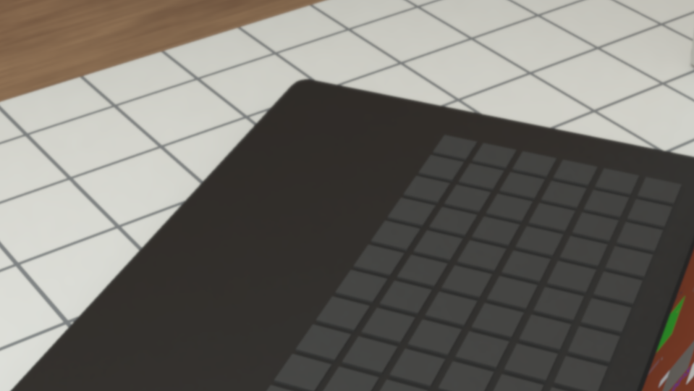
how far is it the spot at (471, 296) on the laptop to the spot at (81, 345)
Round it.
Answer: 0.15 meters.
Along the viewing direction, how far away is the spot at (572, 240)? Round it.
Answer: 0.6 meters.
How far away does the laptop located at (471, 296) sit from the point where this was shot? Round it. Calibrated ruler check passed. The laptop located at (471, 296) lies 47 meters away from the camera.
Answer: About 0.57 meters, going by the photo. Is 47 meters a typo?
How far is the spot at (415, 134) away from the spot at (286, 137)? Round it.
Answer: 0.06 meters.
